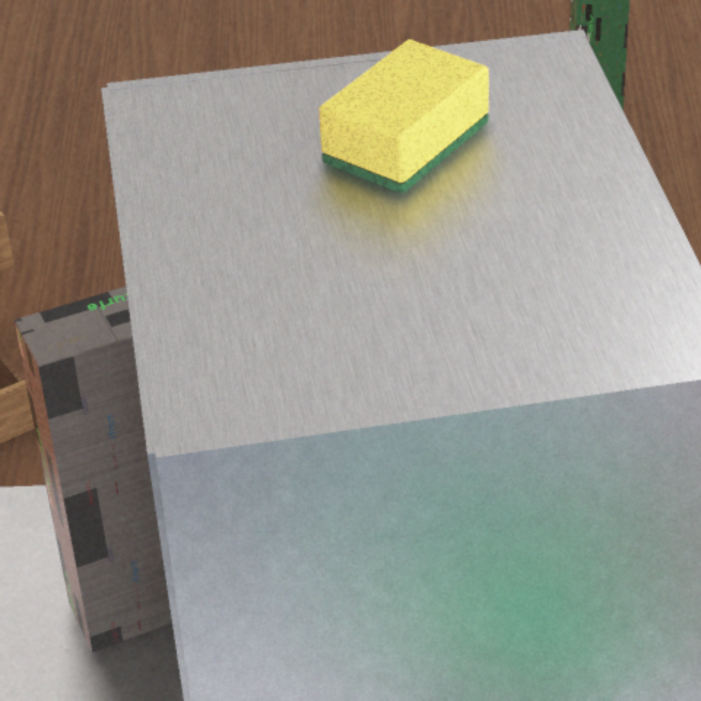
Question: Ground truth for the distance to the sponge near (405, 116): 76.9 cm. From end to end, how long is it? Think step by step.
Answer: Distance = 76.9 cm (given)
Edge pixels: (339, 168), (469, 60)
Apparent size = √((469 - 339)² + (168 - 60)²) = 169 px
Focal length ≈ 1930 px
Actual size = distance · apparent size / focal length = 76.9 · 169 / 1930 = 6.7 cm
